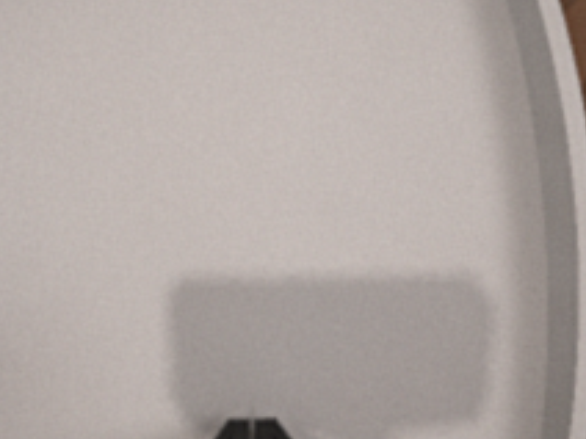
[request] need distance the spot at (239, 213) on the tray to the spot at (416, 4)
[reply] 2.7 inches
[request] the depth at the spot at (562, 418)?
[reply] 3.9 inches
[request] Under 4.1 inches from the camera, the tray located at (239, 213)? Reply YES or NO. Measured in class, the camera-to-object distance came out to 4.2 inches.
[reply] NO
